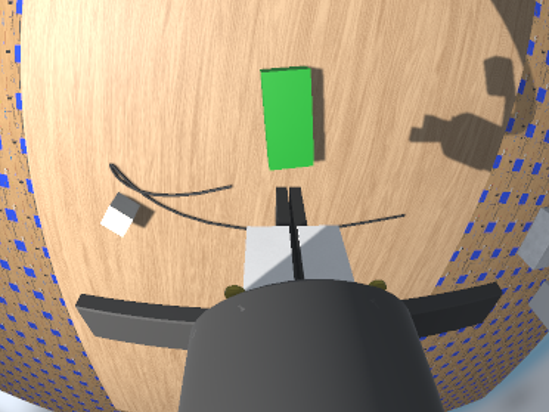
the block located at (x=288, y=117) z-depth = 37.3 cm
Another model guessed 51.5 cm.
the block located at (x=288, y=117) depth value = 37.3 cm
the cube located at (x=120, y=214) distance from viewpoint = 41.5 cm
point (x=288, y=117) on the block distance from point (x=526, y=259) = 249 cm
